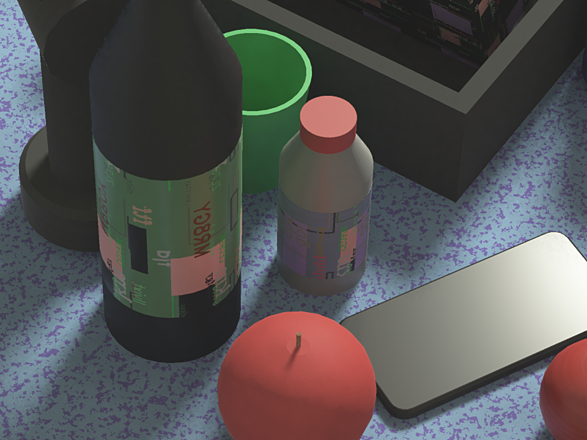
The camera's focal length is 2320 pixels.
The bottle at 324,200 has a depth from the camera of 123.5 centimeters.
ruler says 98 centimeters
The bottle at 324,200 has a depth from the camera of 98 centimeters.
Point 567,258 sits 103.8 centimeters from the camera.
